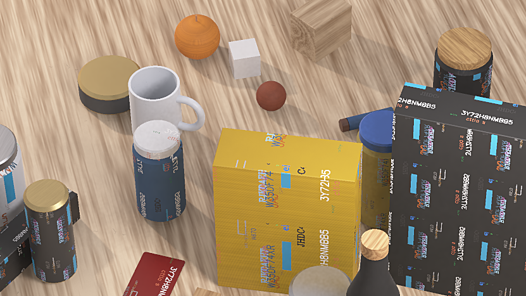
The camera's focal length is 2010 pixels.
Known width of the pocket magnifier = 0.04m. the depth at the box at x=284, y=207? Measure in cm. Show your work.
Physical size: about 16.9 cm
Edges: (215, 209), (360, 213)
Apparent size = sqrt((360 - 215)^2 + (213 - 209)^2) = 145 px
Depth = focal length * physical size / apparent size = 2010 * 16.9 / 145 = 234.3 cm
